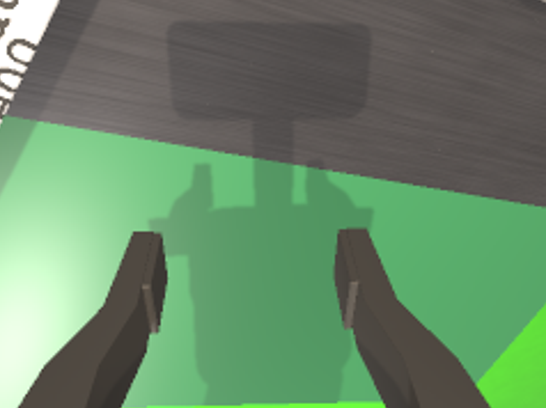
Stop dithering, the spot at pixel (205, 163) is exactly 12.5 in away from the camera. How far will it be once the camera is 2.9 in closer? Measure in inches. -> 9.6 in
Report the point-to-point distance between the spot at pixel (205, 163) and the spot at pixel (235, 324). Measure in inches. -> 6.7 in
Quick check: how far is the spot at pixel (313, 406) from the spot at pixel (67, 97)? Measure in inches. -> 79.3 in
